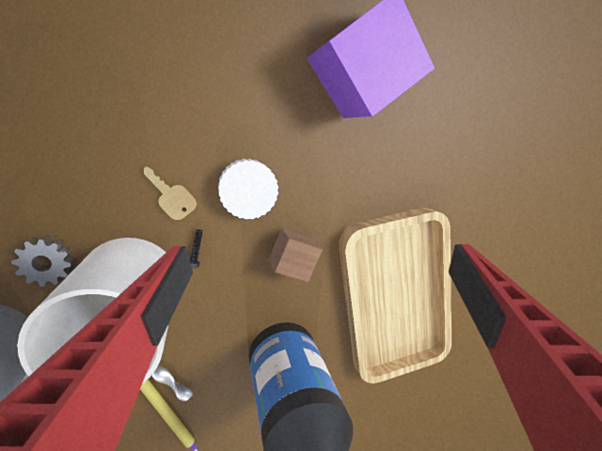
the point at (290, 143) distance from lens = 11 inches
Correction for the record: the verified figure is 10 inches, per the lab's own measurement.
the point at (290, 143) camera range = 10 inches
